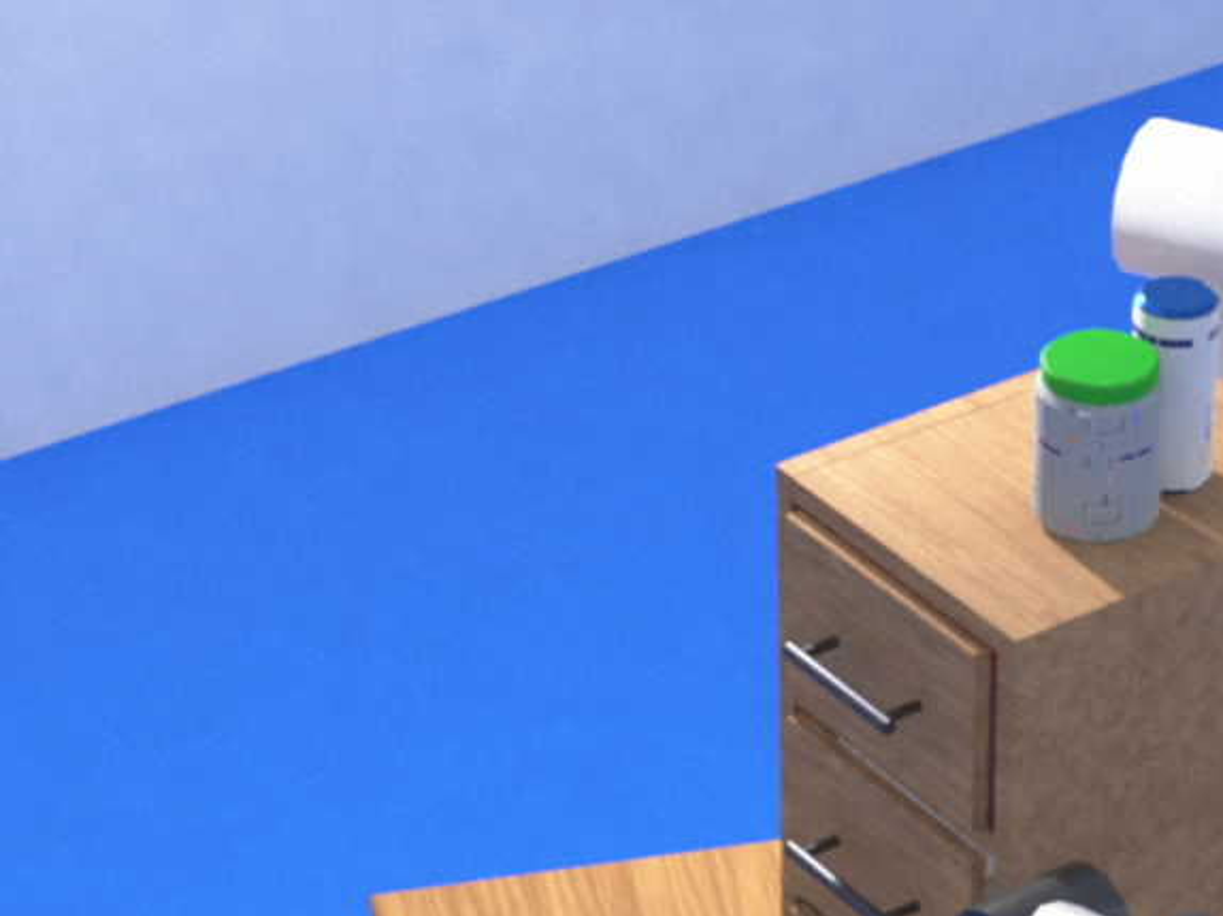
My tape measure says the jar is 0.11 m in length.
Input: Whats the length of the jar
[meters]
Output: 0.11 m
